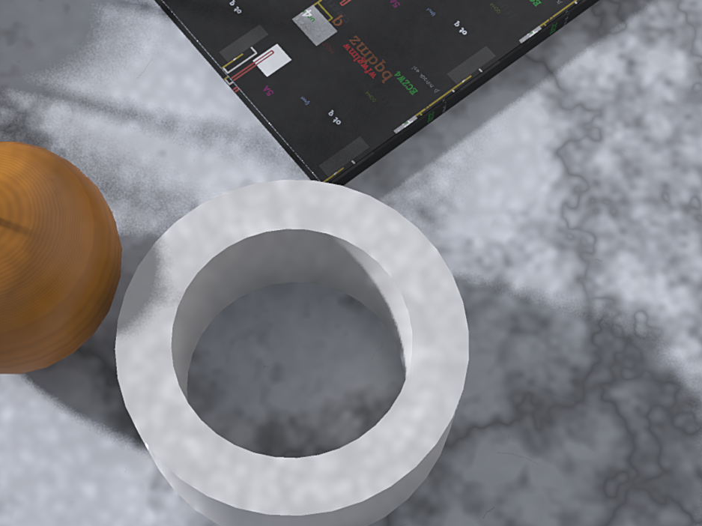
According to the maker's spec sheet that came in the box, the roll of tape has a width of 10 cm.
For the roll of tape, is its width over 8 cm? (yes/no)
yes
